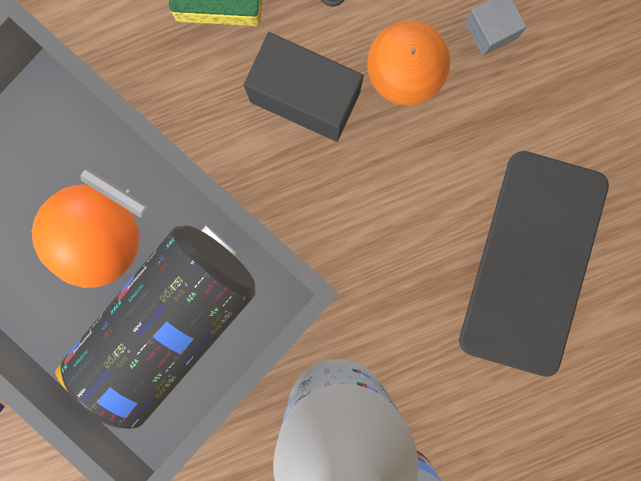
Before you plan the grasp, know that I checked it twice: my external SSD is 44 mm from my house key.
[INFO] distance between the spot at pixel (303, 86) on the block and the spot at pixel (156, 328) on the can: 194 mm
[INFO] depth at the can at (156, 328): 497 mm
